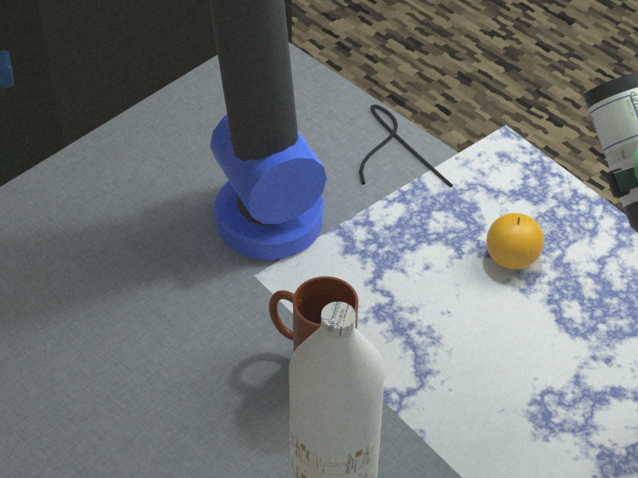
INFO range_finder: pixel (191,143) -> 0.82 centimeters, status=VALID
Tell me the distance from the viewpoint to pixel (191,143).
0.82 centimeters can't be right. It looks like about 175 centimeters.

